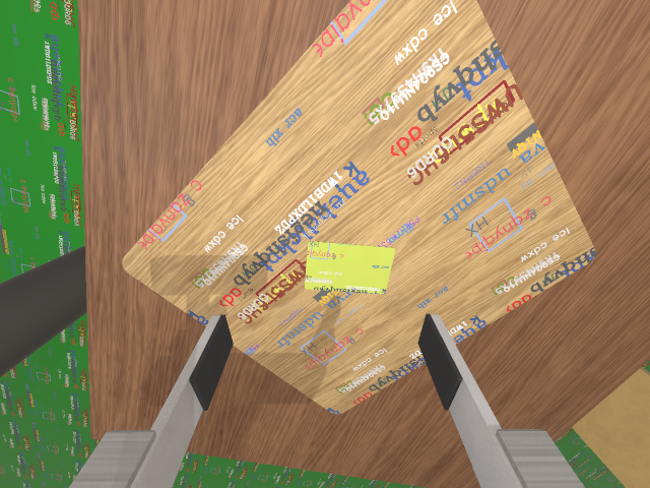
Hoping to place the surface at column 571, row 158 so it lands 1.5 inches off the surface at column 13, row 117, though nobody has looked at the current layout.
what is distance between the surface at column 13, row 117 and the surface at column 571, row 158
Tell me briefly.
roughly 49.3 inches
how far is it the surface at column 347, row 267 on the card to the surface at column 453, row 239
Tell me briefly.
Roughly 4.2 inches.
